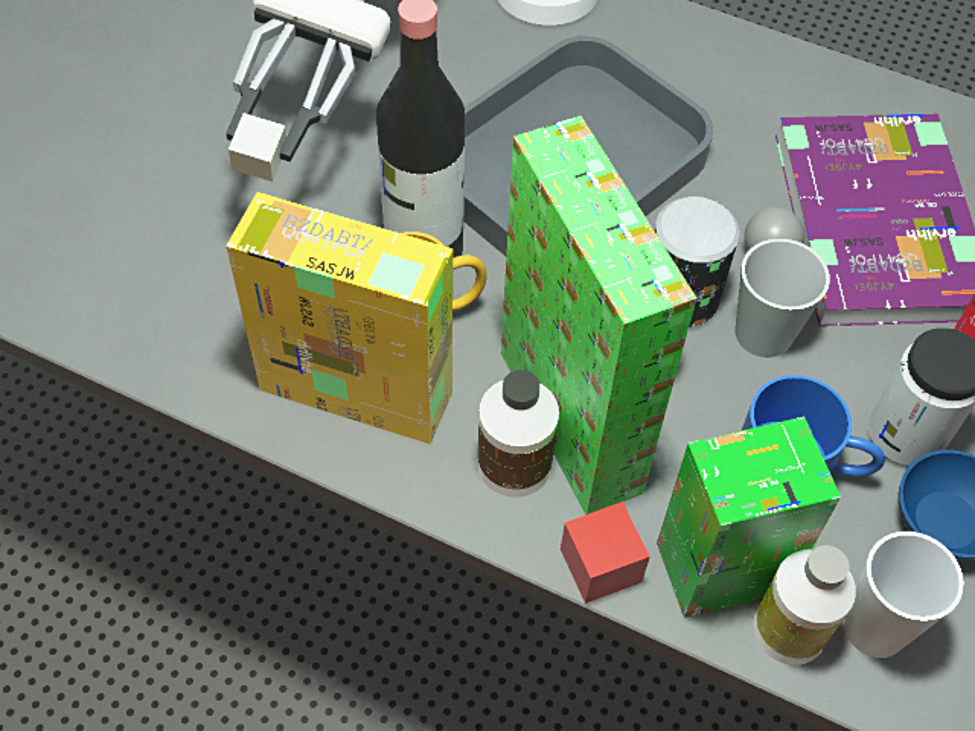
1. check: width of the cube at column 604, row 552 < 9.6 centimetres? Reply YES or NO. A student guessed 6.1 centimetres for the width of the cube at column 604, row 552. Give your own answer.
YES
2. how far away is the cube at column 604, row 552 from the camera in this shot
104.5 centimetres
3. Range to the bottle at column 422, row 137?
109 centimetres
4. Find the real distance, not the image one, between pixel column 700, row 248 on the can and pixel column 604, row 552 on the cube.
28.3 centimetres
